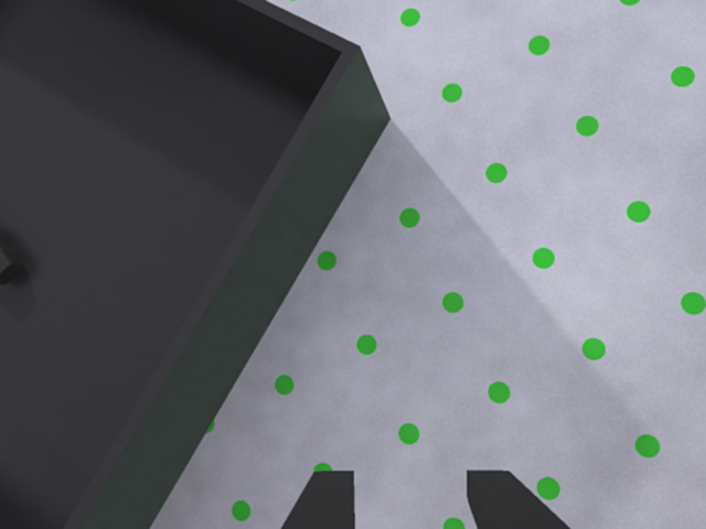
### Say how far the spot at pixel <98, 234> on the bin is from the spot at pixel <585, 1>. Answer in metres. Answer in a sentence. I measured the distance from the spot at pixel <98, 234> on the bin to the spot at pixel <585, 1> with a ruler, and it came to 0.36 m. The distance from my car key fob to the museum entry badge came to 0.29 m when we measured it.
The direct distance between the spot at pixel <98, 234> on the bin and the spot at pixel <585, 1> works out to 0.36 m.

